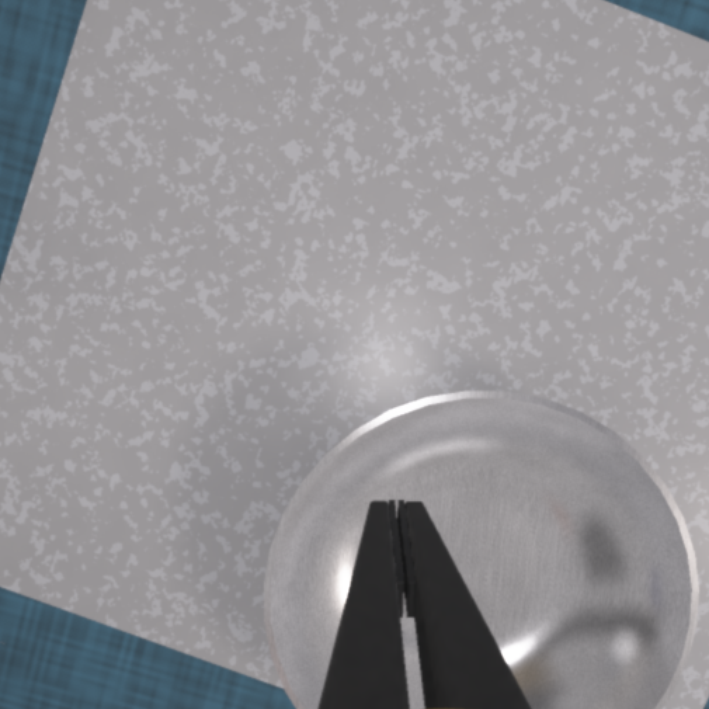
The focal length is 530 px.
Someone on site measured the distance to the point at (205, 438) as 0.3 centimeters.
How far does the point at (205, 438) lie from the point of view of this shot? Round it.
0.3 centimeters can't be right. It looks like about 27 centimeters.
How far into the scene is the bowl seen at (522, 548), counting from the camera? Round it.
Approximately 26 centimeters.
